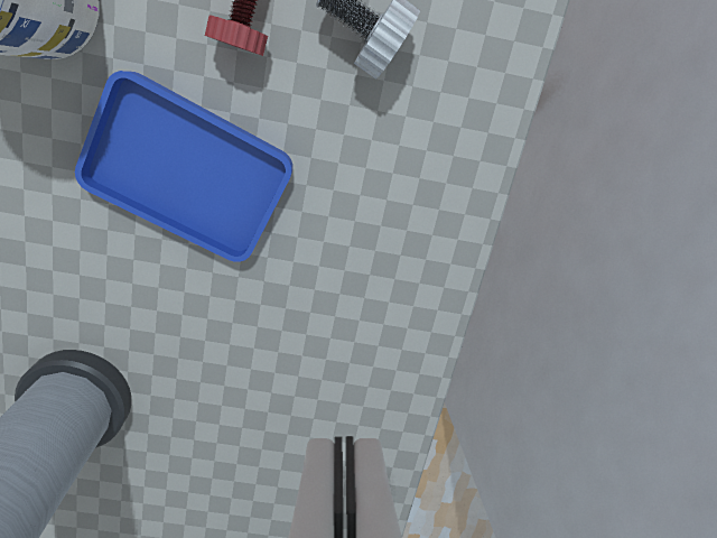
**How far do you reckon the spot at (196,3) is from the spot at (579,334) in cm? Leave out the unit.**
64.8

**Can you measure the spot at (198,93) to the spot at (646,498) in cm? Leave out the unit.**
60.7

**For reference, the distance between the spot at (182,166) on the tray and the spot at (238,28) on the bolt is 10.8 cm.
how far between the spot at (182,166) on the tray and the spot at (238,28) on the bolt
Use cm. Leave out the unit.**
10.8

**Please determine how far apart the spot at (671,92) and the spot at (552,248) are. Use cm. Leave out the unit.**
29

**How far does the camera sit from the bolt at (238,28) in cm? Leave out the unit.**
29.5

